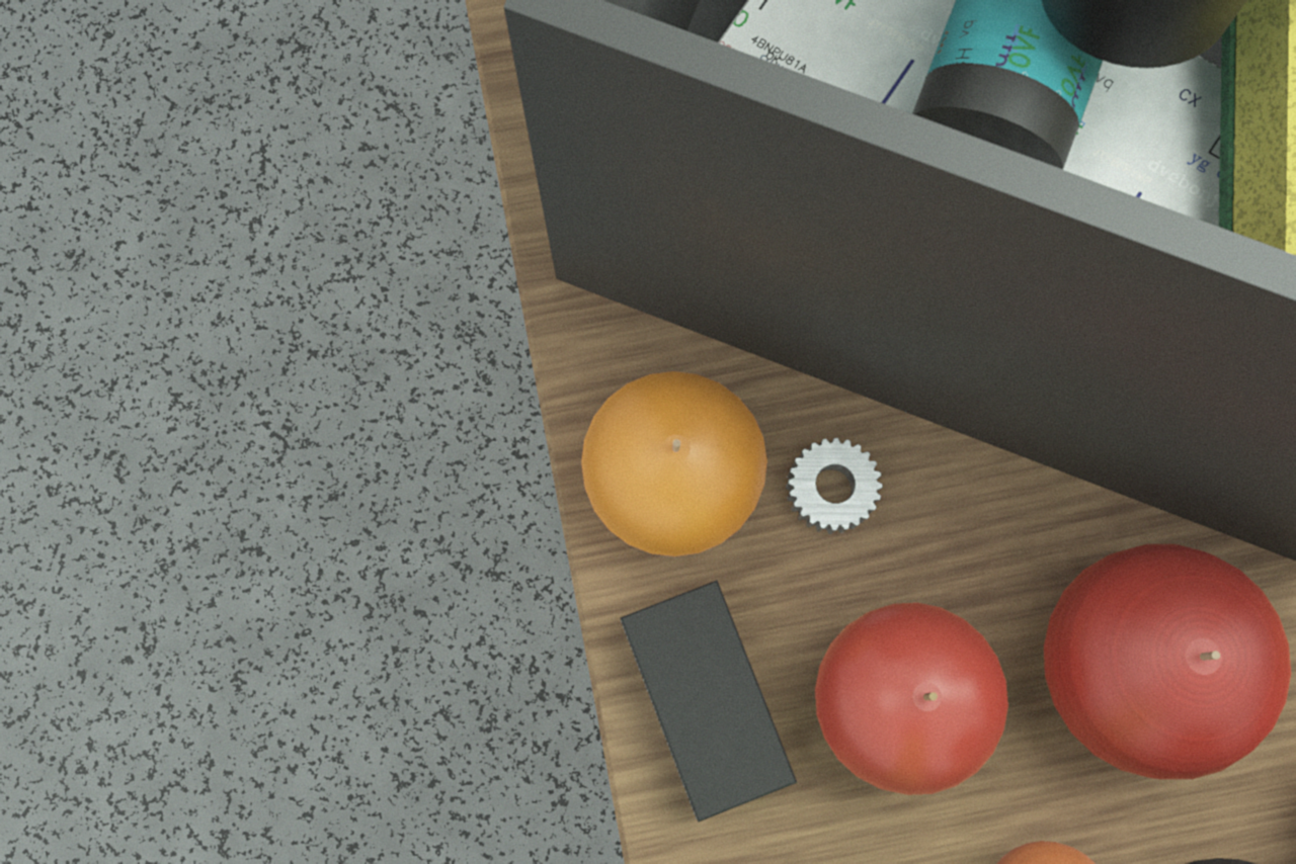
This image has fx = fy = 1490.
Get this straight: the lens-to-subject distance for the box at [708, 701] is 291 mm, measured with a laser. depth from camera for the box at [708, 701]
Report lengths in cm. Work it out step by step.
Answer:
Depth = 29.1 cm (from the question)
No estimate is needed, so the answer is 29.1 cm.
